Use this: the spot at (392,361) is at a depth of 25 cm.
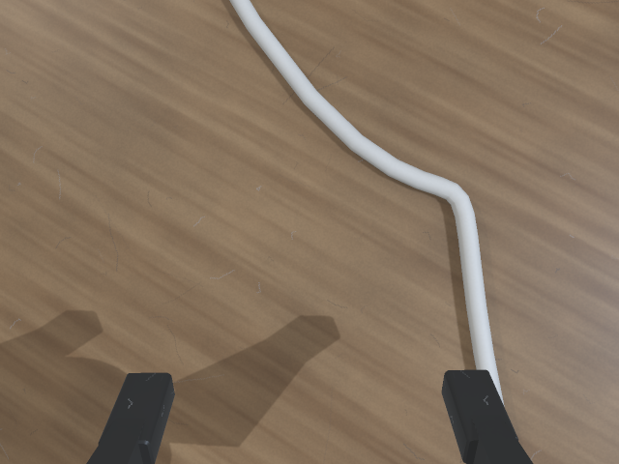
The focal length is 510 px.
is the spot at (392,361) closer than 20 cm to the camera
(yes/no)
no

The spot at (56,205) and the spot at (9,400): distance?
around 10.7 cm

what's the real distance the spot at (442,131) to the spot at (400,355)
around 11.1 cm

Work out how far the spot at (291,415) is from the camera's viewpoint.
around 25.5 cm

